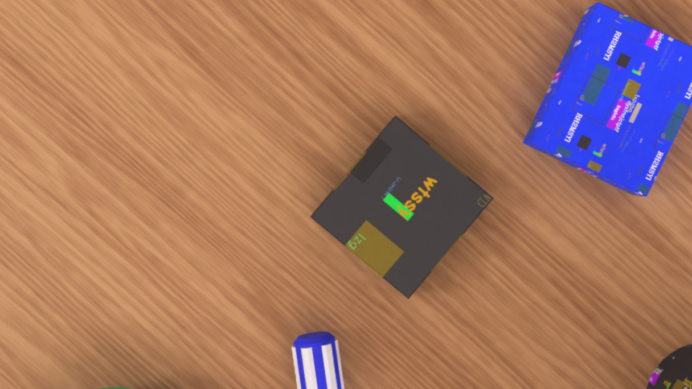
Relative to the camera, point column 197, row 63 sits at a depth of 583 millimetres.
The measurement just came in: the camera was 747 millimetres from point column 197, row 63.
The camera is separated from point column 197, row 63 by 747 millimetres.
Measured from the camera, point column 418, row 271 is 720 millimetres away.
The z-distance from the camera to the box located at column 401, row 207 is 718 millimetres.
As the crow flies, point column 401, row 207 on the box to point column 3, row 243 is 320 millimetres.
